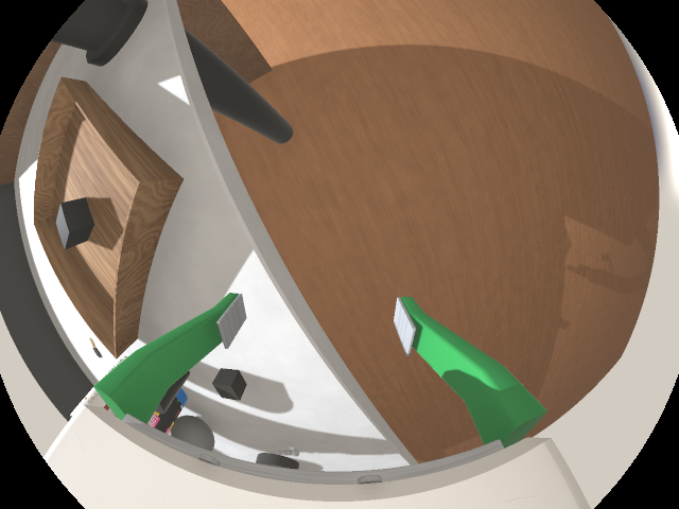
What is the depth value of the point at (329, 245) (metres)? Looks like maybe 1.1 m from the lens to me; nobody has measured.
approx. 0.89 m
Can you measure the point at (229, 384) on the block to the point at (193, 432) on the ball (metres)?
approx. 0.14 m
